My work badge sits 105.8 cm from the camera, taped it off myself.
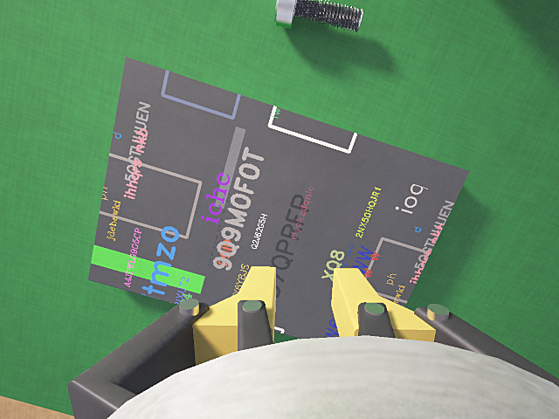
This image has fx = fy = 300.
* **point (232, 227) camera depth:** 15.9 cm.
